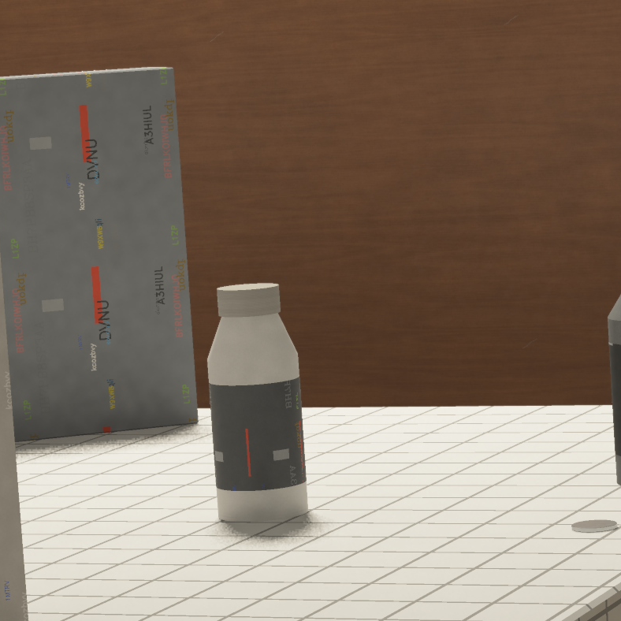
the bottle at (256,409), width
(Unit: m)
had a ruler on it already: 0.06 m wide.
0.06 m

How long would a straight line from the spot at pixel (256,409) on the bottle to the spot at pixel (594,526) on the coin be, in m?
0.25 m

